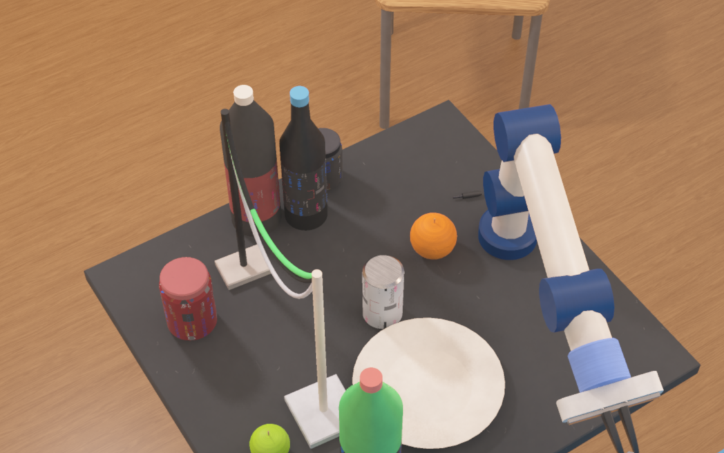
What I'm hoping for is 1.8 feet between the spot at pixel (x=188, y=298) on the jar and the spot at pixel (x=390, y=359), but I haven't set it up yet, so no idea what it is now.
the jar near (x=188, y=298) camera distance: 6.4 feet
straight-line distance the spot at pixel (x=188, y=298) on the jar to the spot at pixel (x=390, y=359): 1.1 feet
